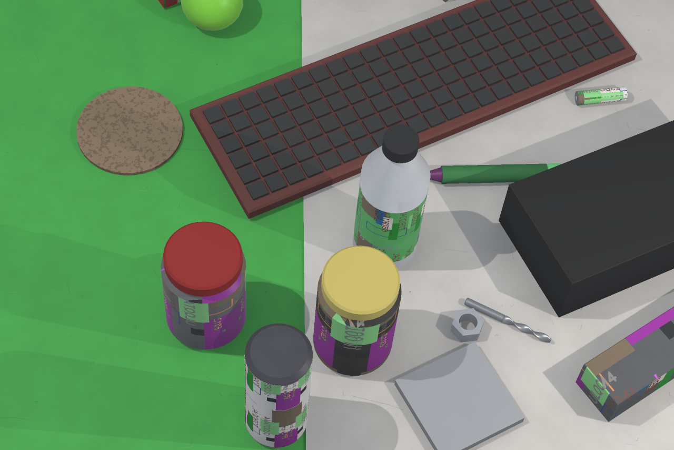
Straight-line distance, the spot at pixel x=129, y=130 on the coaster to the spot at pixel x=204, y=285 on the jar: 26.4 centimeters.
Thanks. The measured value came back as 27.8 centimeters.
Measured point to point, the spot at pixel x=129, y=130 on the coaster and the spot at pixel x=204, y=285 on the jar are 27.8 centimeters apart.
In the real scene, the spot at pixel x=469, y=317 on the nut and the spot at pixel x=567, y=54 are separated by 33.4 centimeters, point to point.
